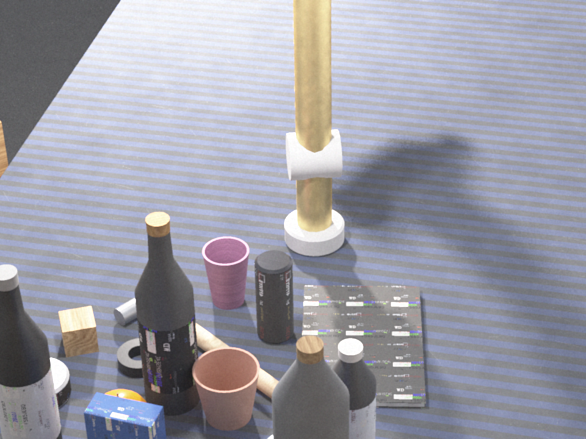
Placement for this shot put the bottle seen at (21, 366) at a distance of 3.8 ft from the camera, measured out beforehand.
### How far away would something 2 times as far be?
7.6 ft.

